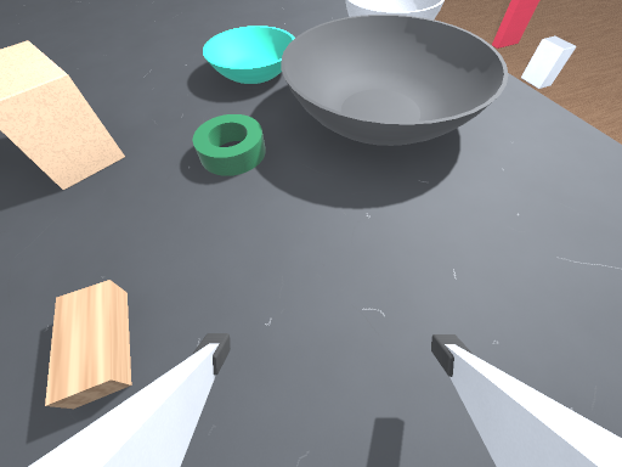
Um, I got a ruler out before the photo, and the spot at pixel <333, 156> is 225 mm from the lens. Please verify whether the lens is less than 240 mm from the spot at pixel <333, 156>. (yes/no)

yes

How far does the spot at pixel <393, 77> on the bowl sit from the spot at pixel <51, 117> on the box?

265 mm

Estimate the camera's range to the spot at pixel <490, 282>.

162 mm

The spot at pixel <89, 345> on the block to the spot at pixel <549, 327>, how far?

221 mm

